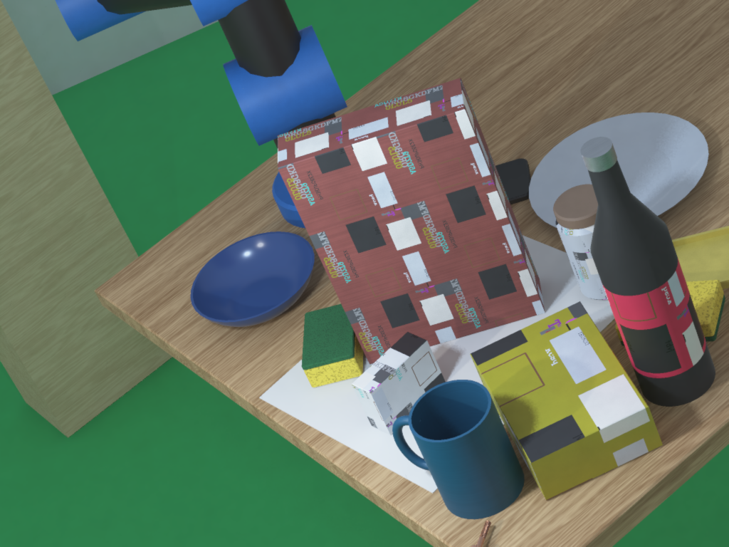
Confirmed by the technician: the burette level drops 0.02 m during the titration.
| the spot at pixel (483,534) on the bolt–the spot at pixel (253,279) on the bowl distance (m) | 0.56 |
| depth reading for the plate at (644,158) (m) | 2.45 |
